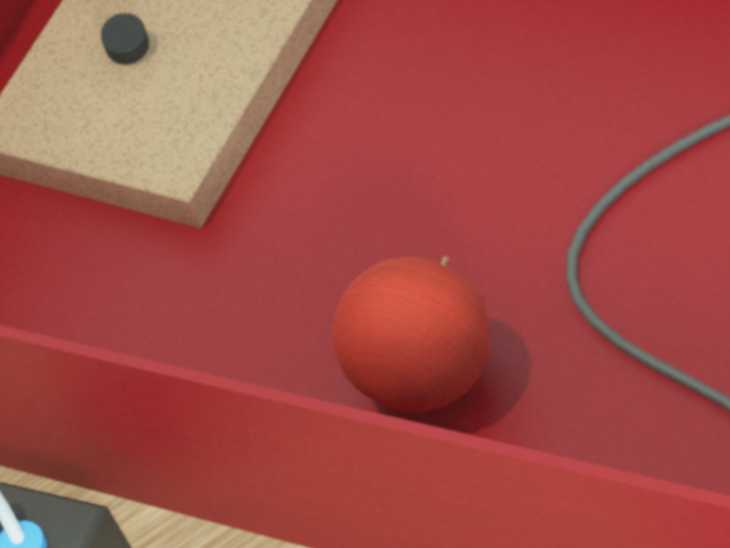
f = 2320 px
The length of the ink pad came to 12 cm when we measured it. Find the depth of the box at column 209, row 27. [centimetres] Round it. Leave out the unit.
112
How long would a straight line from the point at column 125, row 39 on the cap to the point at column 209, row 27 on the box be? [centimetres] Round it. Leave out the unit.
4
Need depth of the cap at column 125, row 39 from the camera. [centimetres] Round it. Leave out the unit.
111
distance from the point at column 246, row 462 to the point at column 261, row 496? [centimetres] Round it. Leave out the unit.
3
